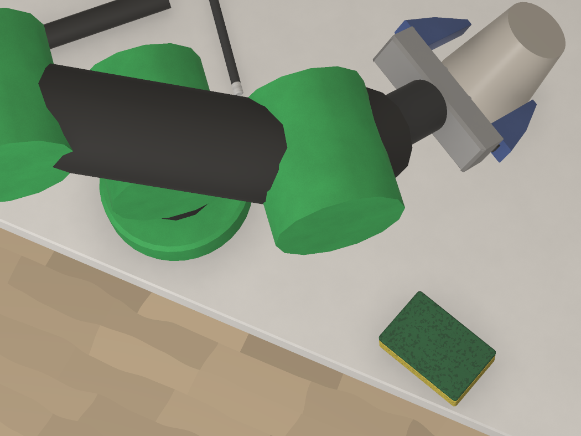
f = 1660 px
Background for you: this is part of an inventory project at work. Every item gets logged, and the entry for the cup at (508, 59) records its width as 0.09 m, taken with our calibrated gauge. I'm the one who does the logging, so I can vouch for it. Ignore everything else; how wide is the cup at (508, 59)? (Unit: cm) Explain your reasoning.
Actual size ≈ 9.0 cm (given)
There's nothing to calculate: the width is 9.0 cm.
